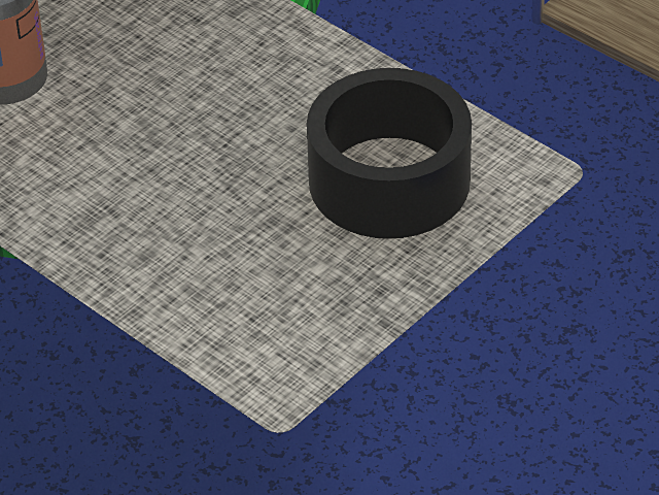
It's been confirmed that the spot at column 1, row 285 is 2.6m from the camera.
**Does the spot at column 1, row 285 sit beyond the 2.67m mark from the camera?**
No.

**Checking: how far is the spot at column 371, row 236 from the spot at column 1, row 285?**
Approximately 1.28m.

